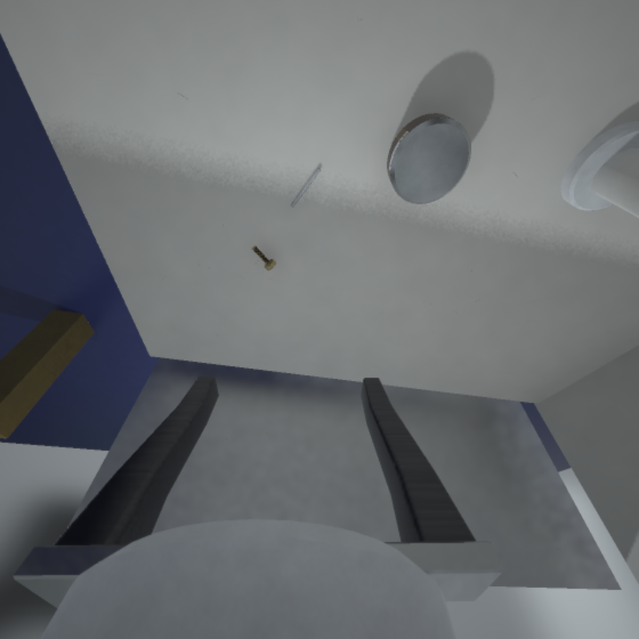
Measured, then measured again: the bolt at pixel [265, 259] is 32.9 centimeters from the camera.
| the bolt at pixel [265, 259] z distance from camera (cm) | 32.9 |
